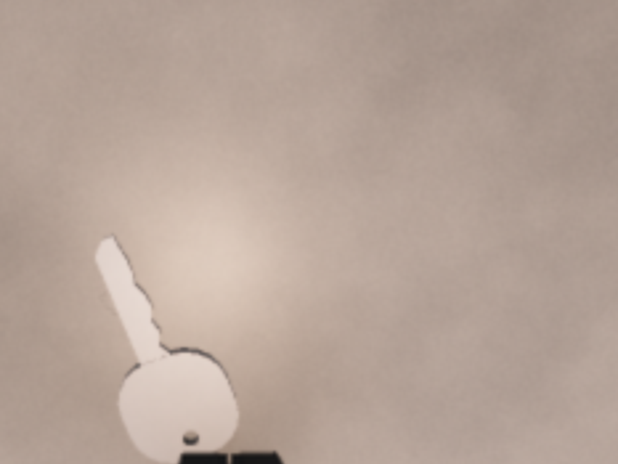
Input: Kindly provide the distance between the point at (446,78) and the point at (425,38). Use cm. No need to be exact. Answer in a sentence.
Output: That's roughly 1 cm.
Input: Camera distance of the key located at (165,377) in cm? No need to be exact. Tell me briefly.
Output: Somewhere near 15 cm.
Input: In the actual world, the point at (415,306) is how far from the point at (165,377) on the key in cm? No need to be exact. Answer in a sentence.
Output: The distance is about 6 cm.
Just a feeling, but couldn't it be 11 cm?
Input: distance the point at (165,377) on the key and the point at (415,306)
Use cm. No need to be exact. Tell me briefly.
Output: Approximately 6 cm.
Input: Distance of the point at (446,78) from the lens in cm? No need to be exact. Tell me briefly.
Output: About 16 cm.
